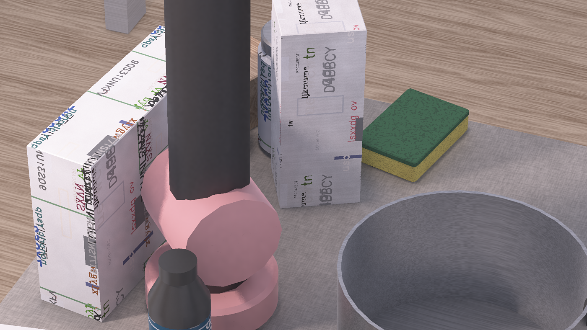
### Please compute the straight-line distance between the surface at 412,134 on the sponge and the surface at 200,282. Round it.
0.4 meters

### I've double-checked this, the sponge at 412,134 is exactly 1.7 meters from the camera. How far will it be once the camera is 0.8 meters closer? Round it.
0.9 meters

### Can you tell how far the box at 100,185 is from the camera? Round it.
1.4 meters

